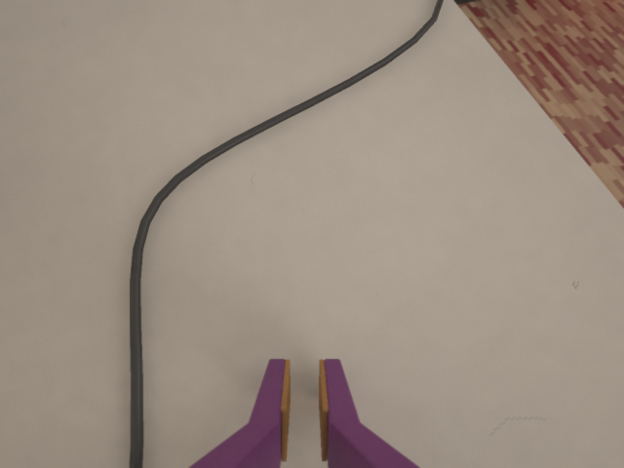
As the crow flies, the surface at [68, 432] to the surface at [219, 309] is 4.8 centimeters.
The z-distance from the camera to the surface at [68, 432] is 9.5 centimeters.
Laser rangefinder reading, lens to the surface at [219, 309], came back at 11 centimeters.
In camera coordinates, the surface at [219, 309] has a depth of 11 centimeters.
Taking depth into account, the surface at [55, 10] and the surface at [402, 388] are 20.9 centimeters apart.
